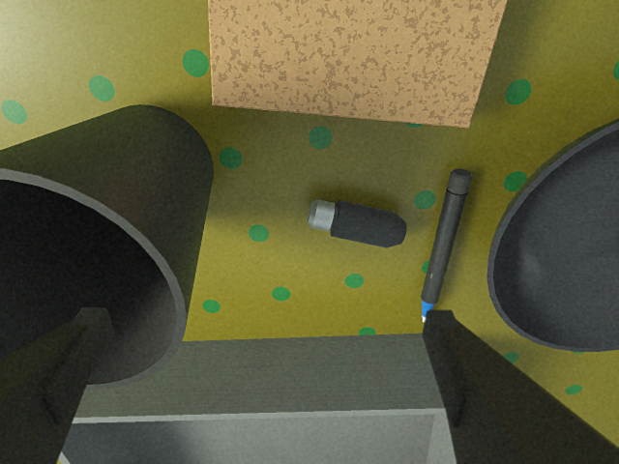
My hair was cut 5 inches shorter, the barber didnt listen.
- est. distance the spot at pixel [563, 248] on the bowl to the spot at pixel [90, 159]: 9 inches
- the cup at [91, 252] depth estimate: 7 inches
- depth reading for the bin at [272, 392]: 10 inches
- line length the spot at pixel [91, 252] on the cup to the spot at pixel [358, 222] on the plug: 5 inches
